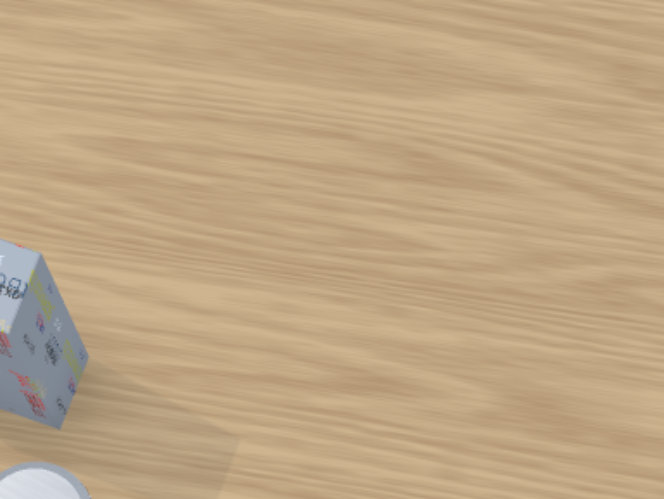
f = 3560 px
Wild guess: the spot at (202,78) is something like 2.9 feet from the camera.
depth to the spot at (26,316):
5.1 feet
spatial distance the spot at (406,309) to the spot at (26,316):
0.8 feet
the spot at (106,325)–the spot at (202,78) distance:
0.4 feet
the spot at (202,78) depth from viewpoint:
5.8 feet
